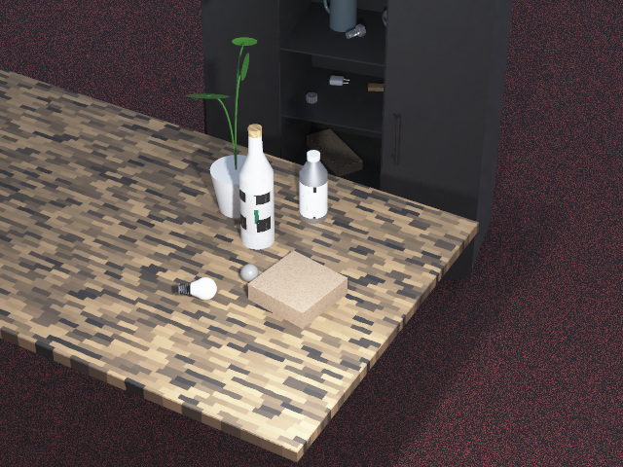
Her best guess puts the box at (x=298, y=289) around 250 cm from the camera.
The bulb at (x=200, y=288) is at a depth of 297 cm.
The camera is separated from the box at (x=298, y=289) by 296 cm.
